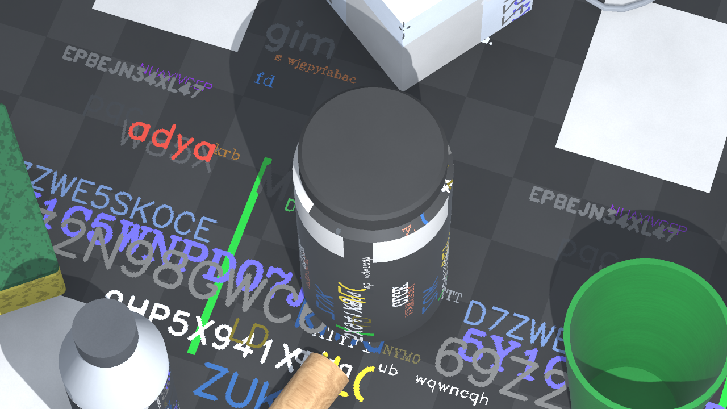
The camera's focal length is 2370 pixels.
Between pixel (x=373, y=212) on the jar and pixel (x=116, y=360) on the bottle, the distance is 0.139 meters.
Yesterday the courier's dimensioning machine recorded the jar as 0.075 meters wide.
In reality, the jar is 0.075 meters wide.
